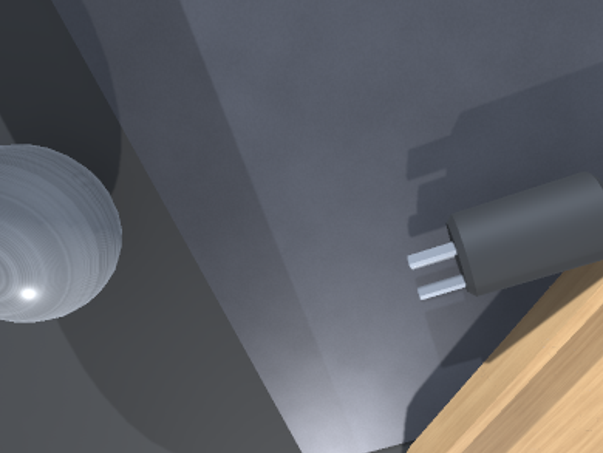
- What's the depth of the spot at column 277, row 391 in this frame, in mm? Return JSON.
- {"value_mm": 229}
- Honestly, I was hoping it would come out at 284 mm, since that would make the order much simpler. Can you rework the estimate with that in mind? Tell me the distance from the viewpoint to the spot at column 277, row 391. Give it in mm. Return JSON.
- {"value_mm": 229}
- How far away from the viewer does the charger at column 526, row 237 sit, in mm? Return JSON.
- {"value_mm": 168}
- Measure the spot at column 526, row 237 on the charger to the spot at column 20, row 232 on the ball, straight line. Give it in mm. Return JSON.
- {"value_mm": 145}
